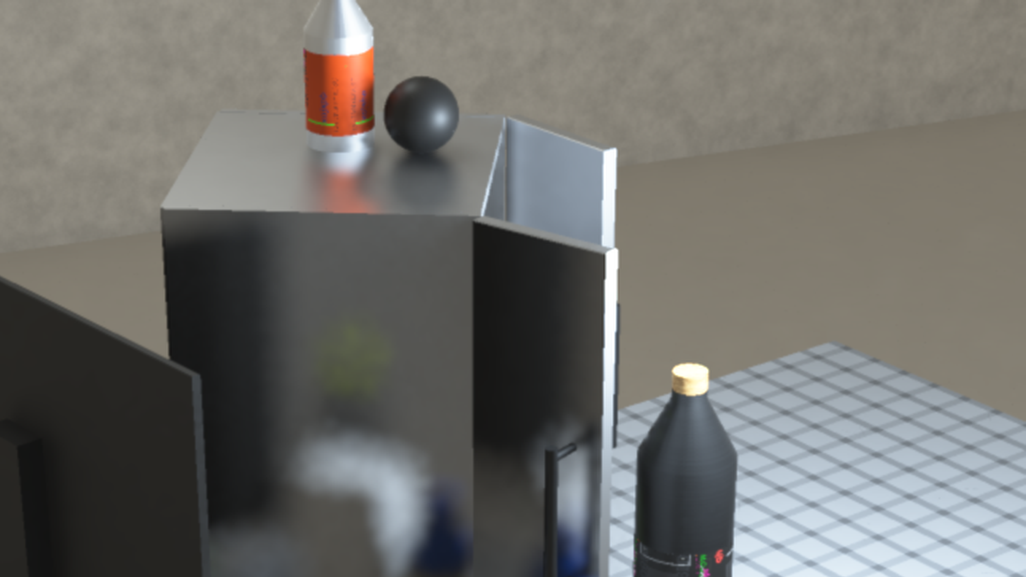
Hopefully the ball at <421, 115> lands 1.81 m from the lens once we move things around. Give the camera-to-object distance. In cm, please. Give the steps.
Physical size ≈ 6.5 cm
Endpoints: (383, 114), (458, 114)
Size in pixels = 458 − 383 = 75 px
Focal length ≈ 2470 px
Distance = focal length × physical size ÷ size in pixels = 2470 × 6.5 ÷ 75 = 214.1 cm
